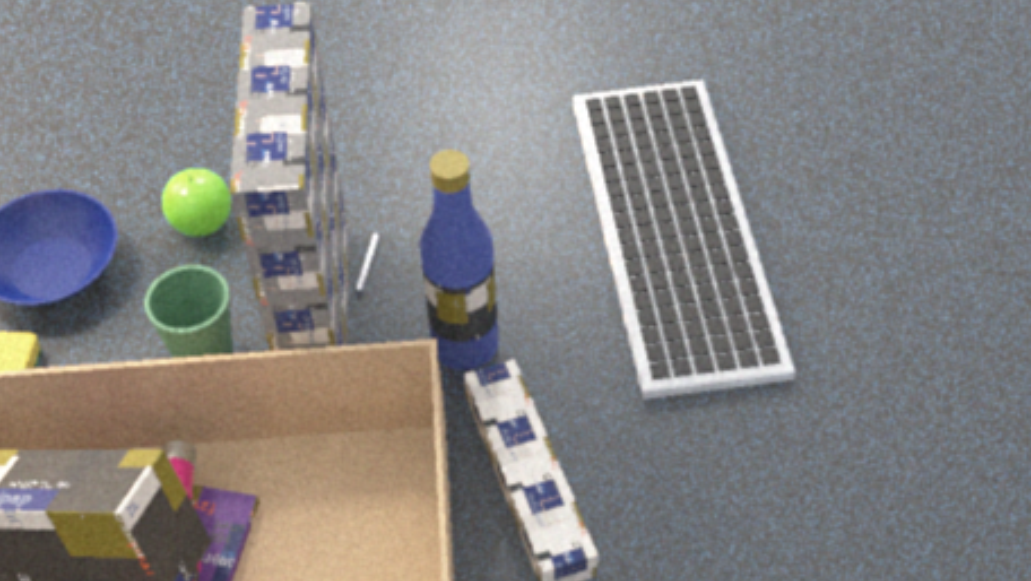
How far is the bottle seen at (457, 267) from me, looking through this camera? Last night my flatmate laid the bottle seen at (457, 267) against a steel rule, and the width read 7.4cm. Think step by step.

Actual size ≈ 7.4 cm (given)
Endpoints: (421, 262), (491, 257)
Apparent size = √((491 − 421)² + (262 − 257)²) = 70 px
Focal length ≈ 1550 px
Distance = focal length × actual size ÷ apparent size = 1550 × 7.4 ÷ 70 = 163.9 cm
